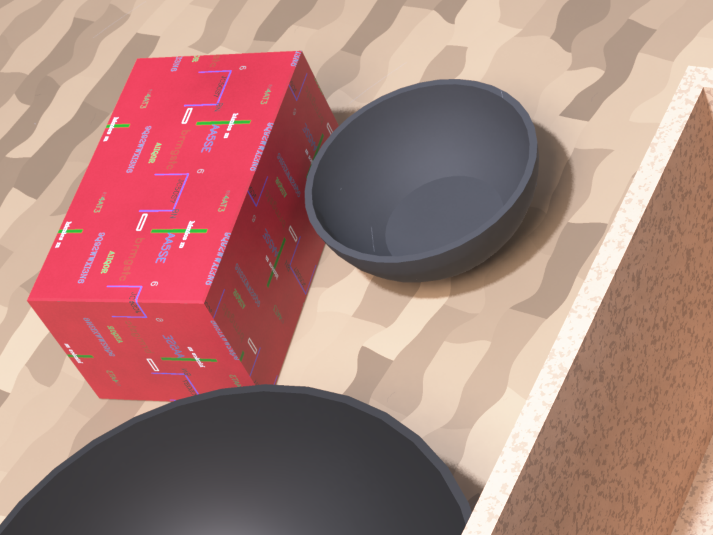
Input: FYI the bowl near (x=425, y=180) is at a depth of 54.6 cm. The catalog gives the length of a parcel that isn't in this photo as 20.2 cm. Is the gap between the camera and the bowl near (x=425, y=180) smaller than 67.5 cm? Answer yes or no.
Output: yes
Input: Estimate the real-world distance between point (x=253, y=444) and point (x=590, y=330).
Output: Straight line: 11.7 cm.
